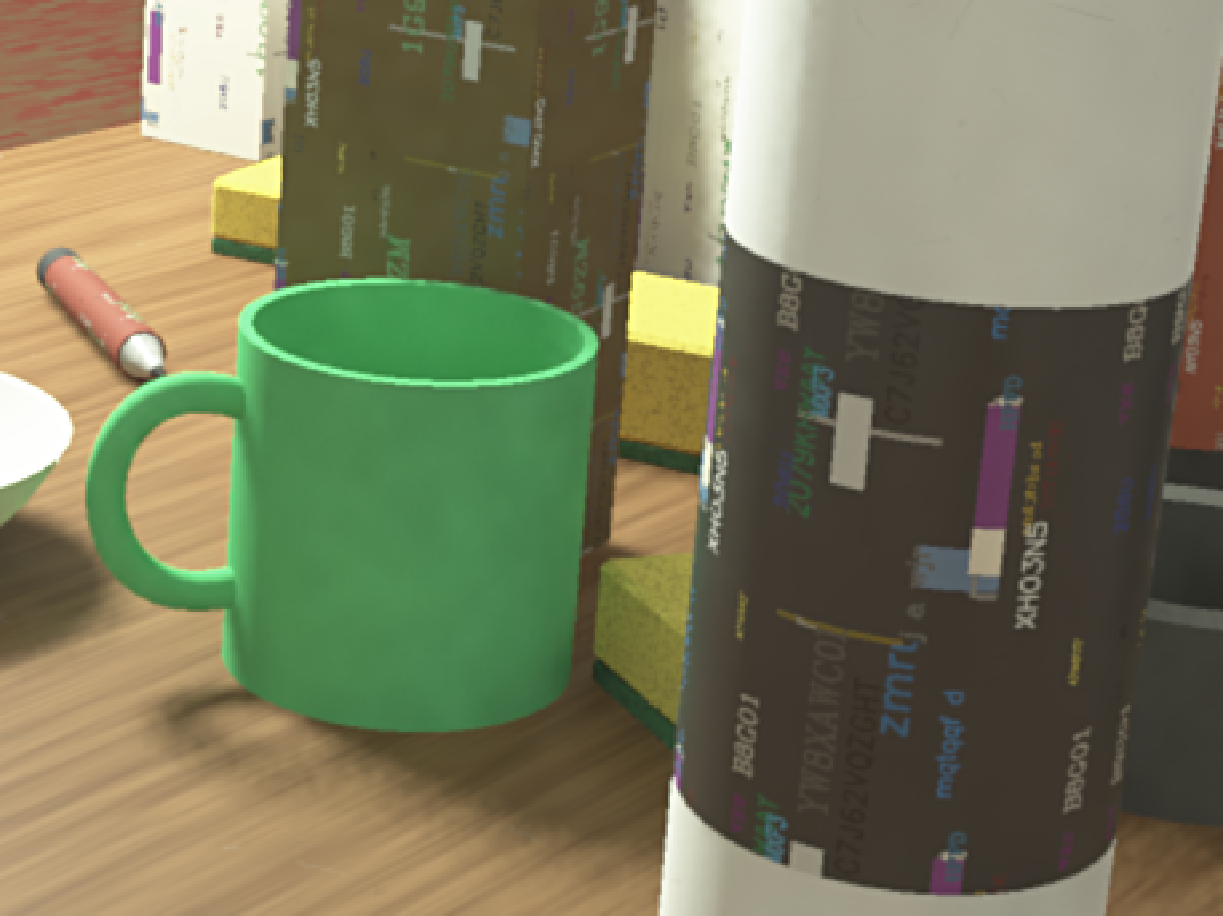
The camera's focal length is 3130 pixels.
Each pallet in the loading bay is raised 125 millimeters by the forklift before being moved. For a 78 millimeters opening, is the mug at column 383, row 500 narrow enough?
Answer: no
